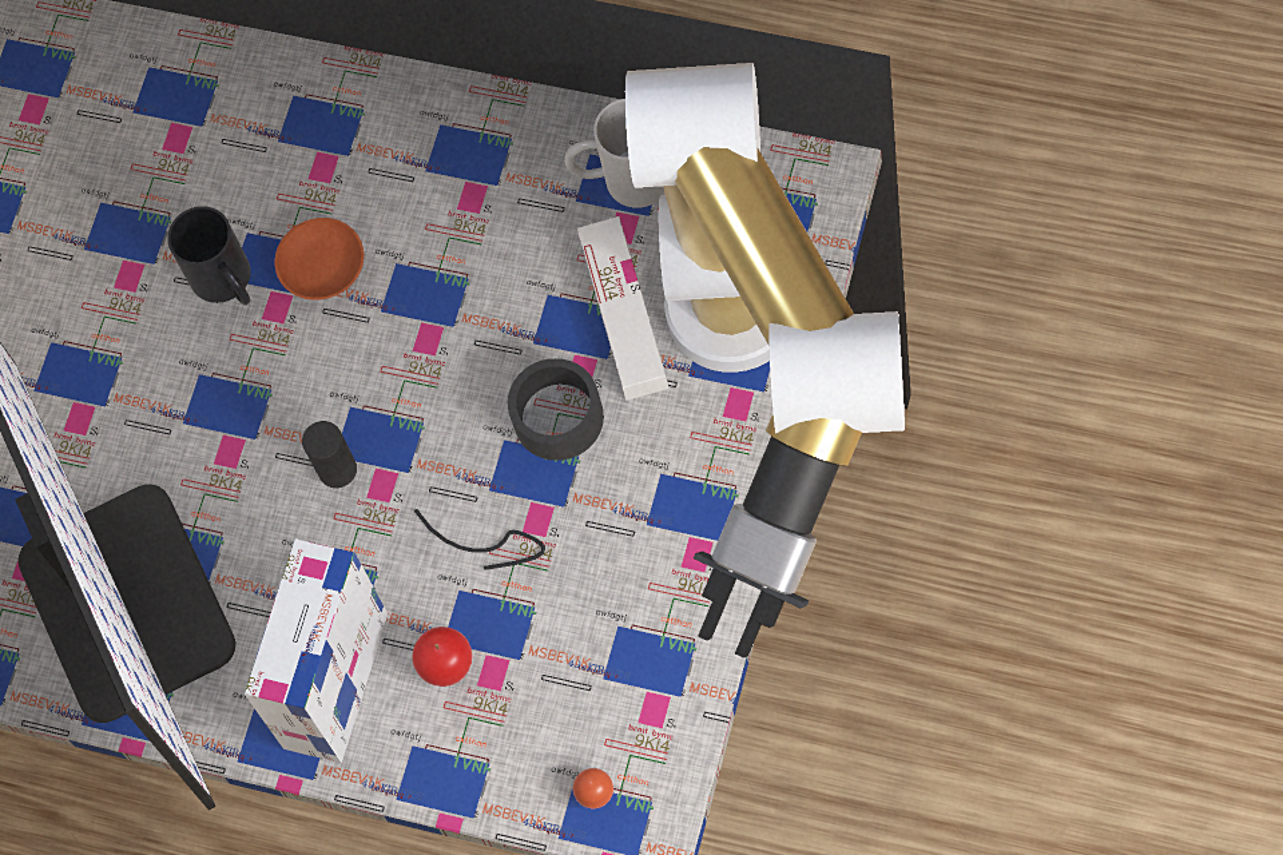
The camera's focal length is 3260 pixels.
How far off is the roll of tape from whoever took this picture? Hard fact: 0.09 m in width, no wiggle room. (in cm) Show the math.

True span ≈ 9.0 cm (from the question)
Edge pixels: (512, 421), (598, 397)
Apparent span = √((598 − 512)² + (421 − 397)²) = 89 px
Depth = focal length × true span / apparent span = 3260 × 9.0 / 89 = 329.7 cm
